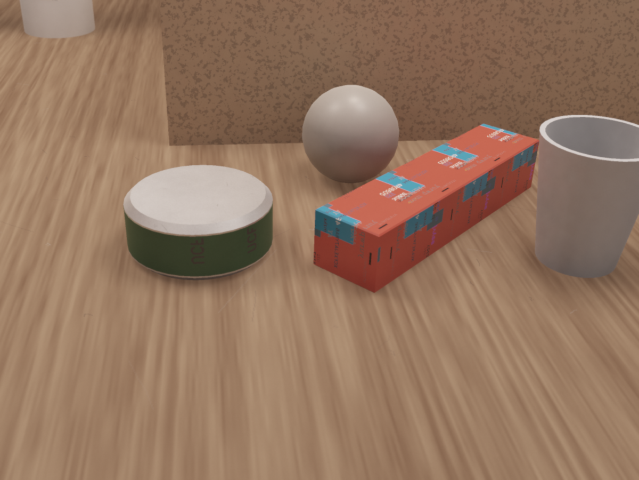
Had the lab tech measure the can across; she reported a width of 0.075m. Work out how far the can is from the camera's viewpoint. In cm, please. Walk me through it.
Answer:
Real size ≈ 7.5 cm (given)
Endpoints: (125, 222), (272, 222)
Size in the image = 272 - 125 = 147 px
Focal length ≈ 770 px
Depth = focal length · real size / size in the image = 770 · 7.5 / 147 = 39.3 cm
